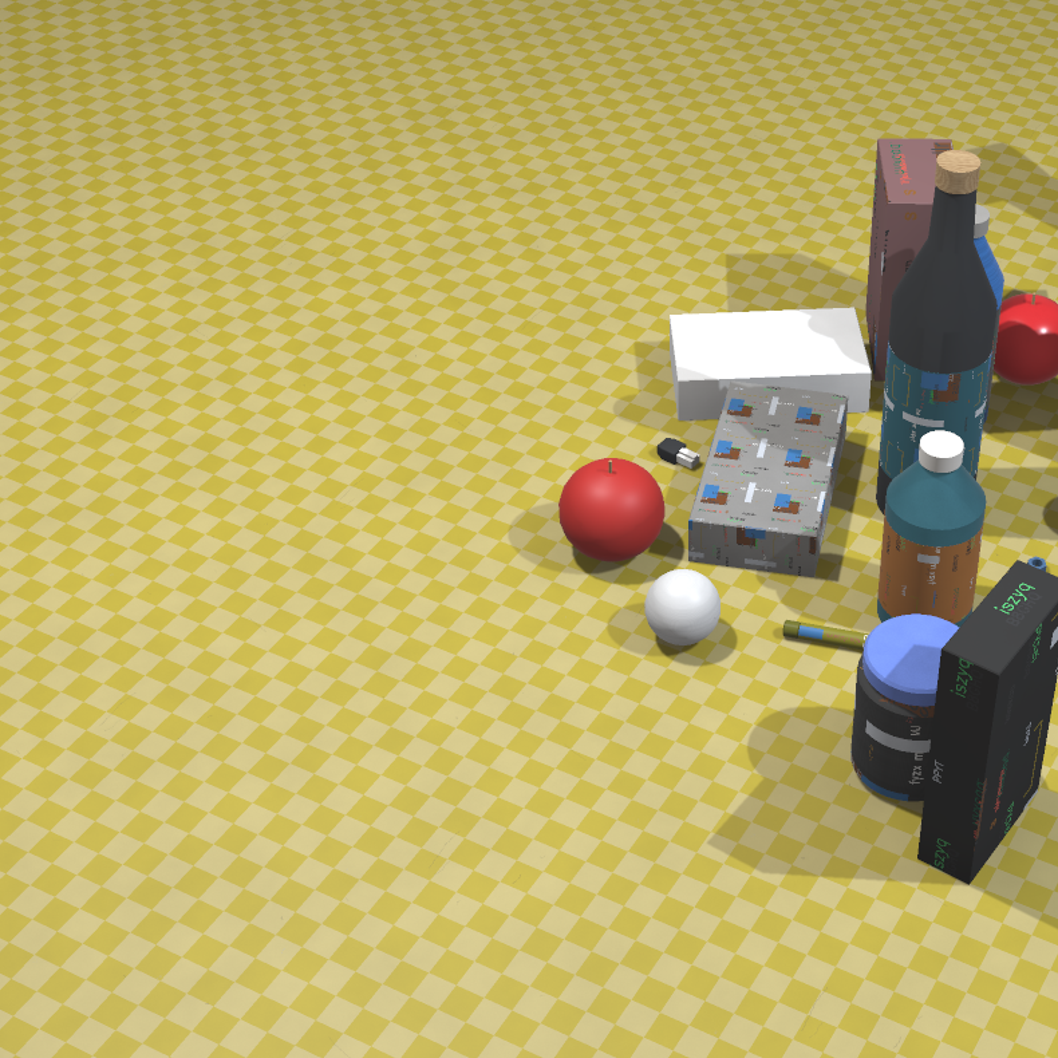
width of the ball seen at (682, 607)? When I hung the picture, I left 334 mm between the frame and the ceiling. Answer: Around 51 mm
